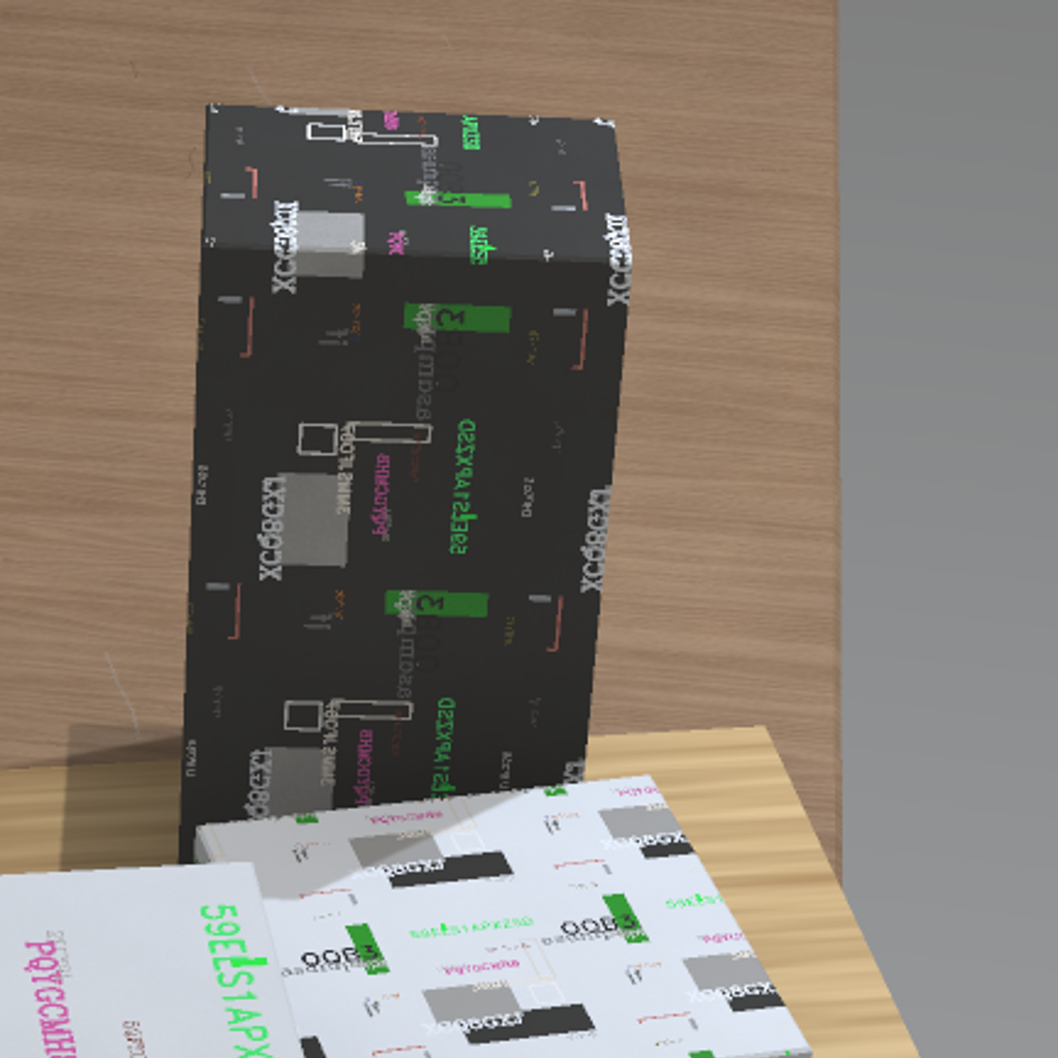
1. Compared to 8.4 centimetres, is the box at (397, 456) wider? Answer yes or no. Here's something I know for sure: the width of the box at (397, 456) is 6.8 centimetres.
No
